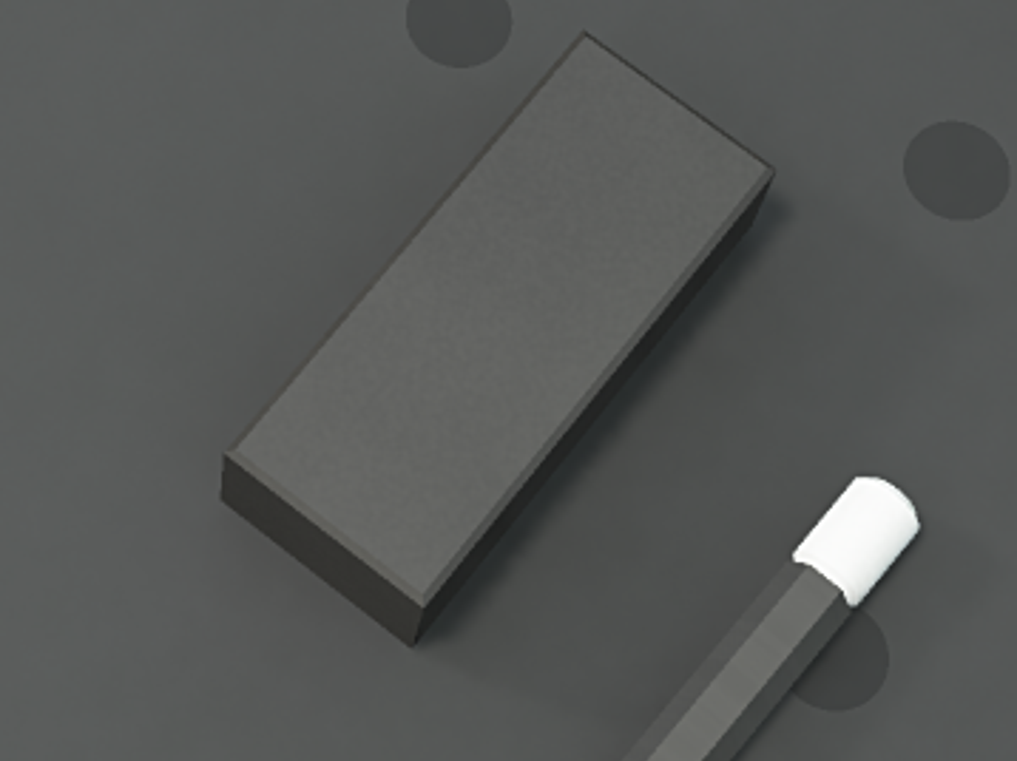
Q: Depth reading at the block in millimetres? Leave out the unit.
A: 327
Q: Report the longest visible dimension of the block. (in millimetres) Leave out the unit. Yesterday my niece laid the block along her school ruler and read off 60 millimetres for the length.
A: 60
